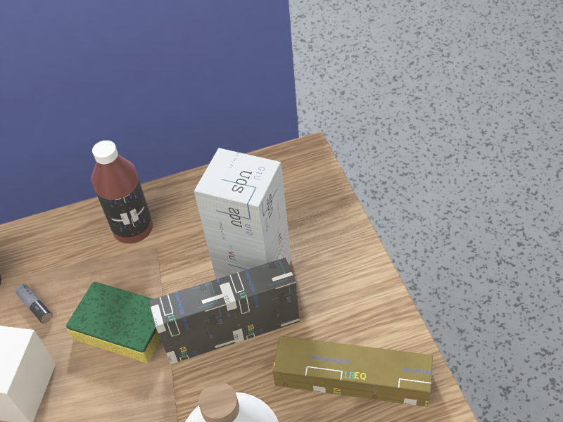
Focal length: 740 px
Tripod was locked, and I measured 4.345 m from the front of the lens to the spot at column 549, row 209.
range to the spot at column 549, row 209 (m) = 4.345
